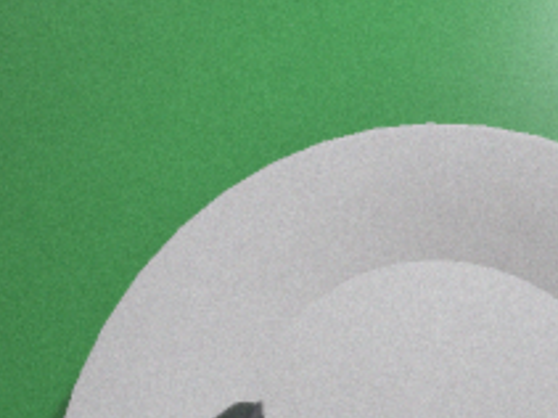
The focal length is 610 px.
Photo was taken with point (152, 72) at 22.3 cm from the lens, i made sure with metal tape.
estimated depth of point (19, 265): 19.7 cm
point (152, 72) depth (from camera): 22.3 cm
